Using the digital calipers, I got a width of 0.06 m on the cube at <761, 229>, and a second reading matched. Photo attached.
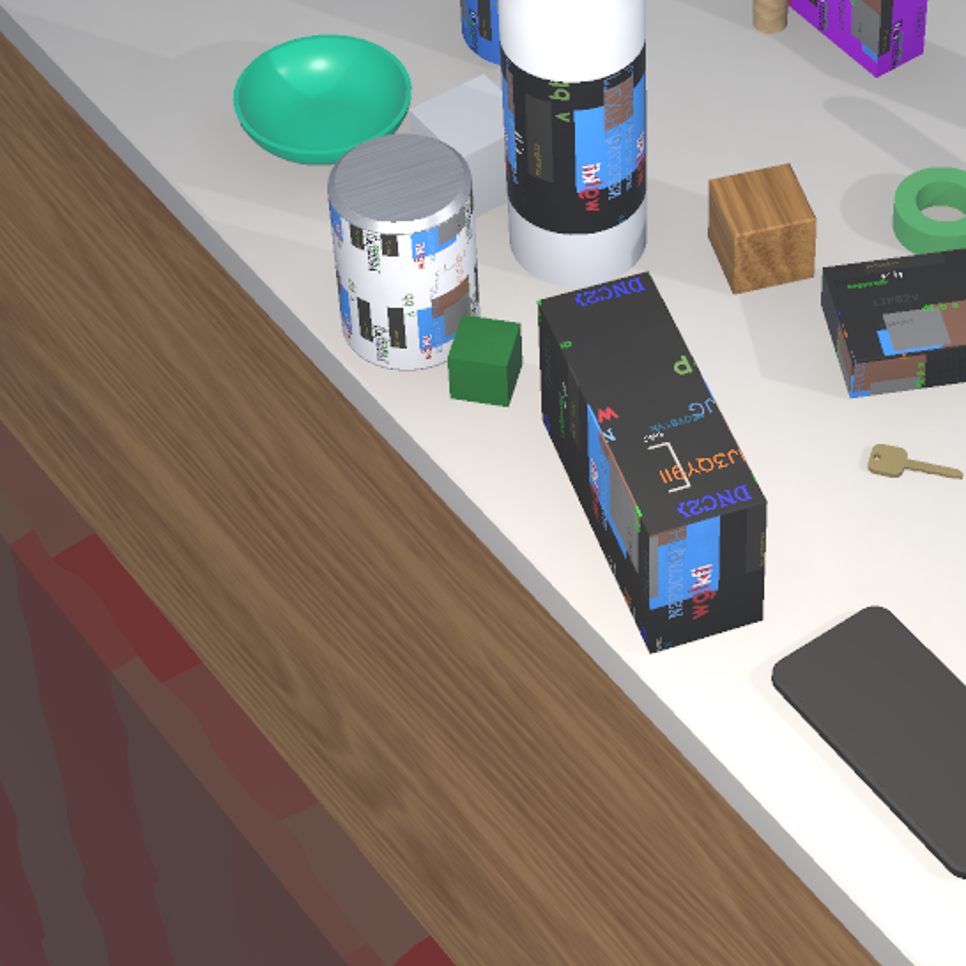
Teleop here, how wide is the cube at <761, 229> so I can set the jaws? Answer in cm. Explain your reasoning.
Actual size ≈ 6.0 cm (given)
There's nothing to calculate: the width is 6.0 cm.
